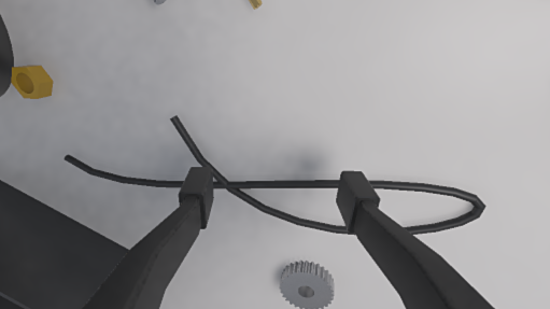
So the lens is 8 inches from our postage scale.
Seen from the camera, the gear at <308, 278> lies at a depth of 7.4 inches.
